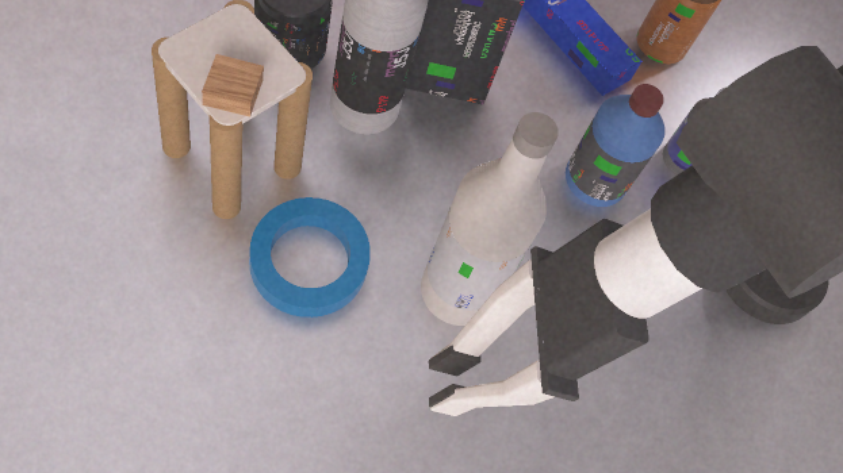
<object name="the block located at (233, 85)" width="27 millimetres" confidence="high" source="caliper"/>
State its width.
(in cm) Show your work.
True span = 2.7 cm (your figure)
No estimate is needed, so the answer is 2.7 cm.
